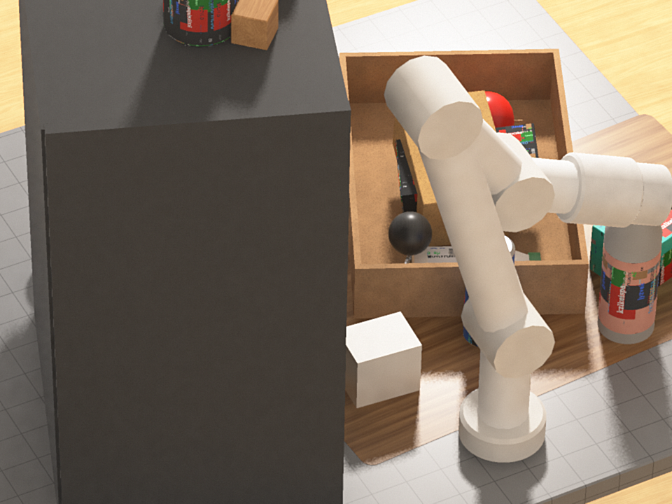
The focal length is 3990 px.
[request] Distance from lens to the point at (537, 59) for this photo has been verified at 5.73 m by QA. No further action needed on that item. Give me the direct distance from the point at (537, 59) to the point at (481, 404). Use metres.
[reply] 0.71 m
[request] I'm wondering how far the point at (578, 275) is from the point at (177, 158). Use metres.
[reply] 0.86 m
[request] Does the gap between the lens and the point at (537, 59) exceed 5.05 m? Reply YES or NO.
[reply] YES
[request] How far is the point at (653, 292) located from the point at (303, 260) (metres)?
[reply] 0.68 m
